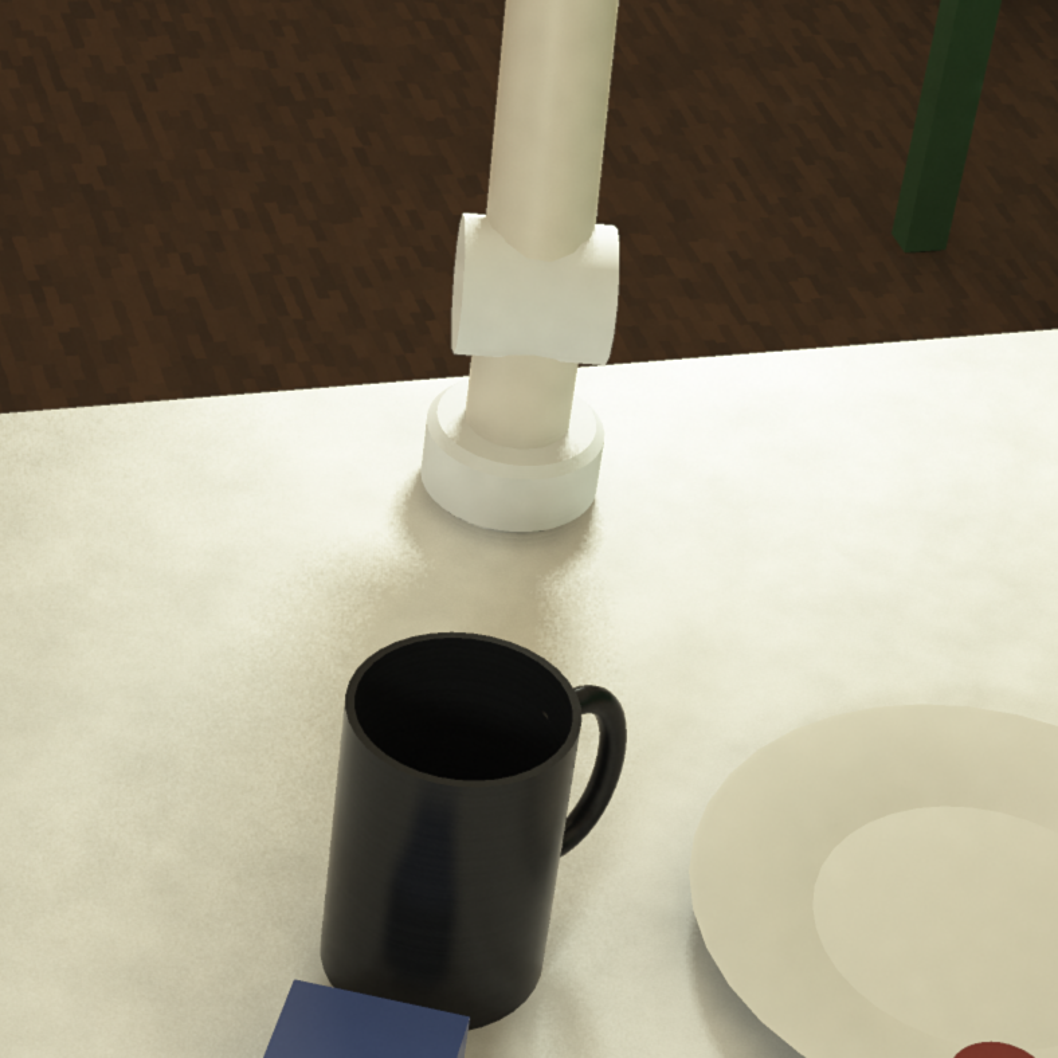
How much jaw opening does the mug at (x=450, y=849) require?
78 mm
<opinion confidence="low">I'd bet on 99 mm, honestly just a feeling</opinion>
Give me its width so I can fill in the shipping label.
78 mm
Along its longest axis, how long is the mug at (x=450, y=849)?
126 mm
